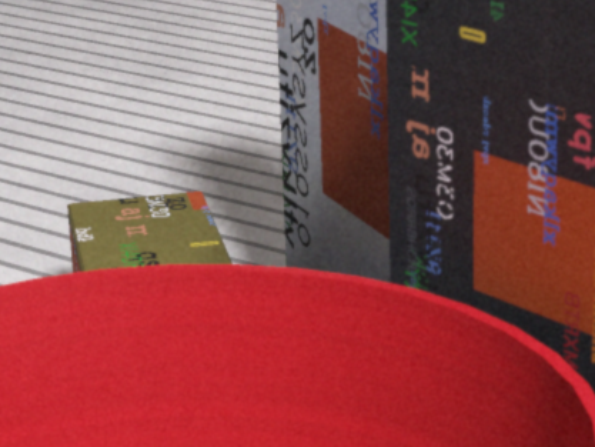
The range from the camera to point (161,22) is 100.3 centimetres.
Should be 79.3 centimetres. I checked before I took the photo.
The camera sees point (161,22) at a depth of 79.3 centimetres.
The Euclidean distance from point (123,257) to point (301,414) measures 13.1 centimetres.
